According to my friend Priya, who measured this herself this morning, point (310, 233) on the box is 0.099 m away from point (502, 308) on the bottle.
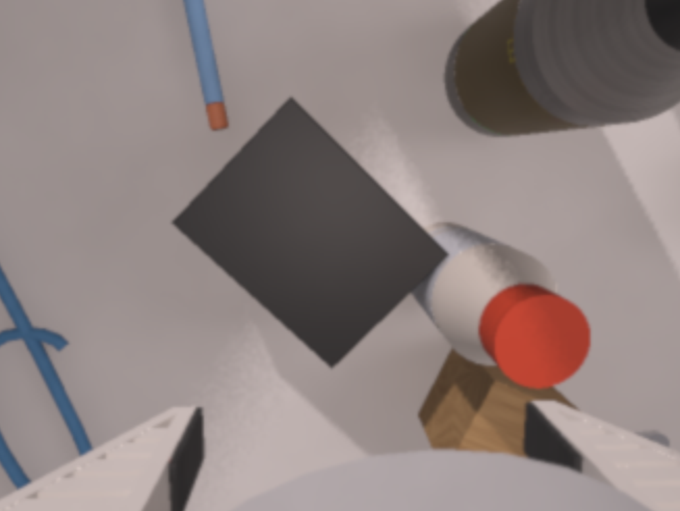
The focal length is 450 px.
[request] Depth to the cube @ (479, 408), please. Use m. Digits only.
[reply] 0.275
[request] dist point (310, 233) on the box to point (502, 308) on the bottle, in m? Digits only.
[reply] 0.099
